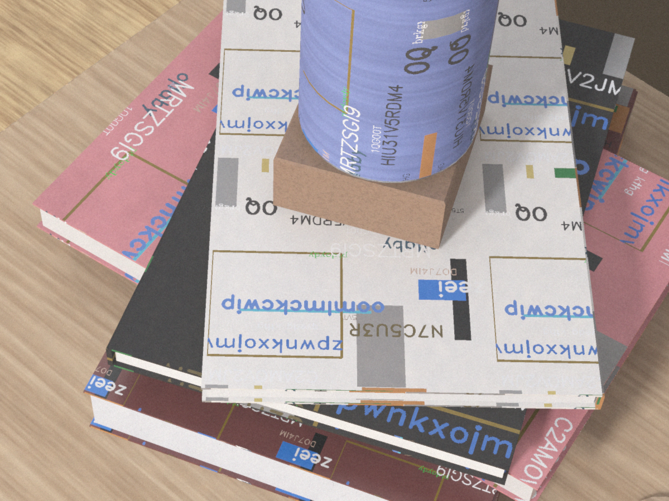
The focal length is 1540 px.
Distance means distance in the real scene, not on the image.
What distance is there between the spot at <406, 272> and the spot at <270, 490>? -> Approximately 98 mm
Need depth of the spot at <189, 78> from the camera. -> Approximately 645 mm
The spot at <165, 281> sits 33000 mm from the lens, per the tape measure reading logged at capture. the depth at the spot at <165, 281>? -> I think there's been a mix-up: it looks like 569 mm, not 33000 mm.
